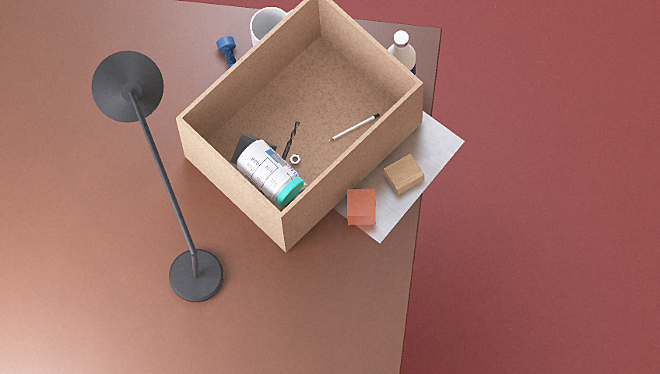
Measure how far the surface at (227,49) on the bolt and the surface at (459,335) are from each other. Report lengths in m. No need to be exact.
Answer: 1
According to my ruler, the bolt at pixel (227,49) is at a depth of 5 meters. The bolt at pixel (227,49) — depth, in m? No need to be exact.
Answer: 5
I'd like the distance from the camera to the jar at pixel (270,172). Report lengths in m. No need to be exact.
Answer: 4.7
